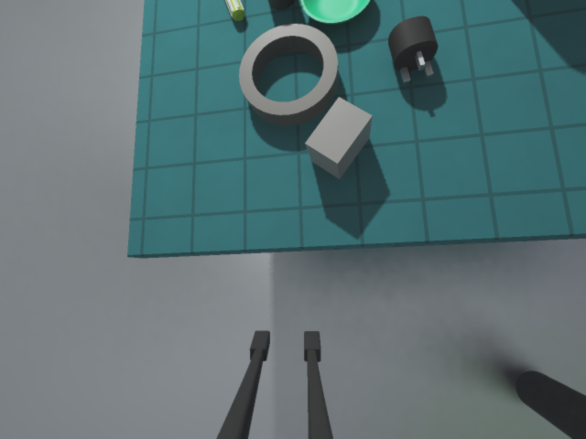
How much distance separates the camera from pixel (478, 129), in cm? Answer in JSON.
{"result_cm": 30.4}
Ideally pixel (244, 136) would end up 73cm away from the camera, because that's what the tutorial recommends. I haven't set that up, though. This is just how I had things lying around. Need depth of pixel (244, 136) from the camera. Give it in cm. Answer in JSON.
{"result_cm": 34.9}
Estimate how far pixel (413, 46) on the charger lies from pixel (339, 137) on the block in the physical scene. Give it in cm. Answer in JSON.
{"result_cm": 11.2}
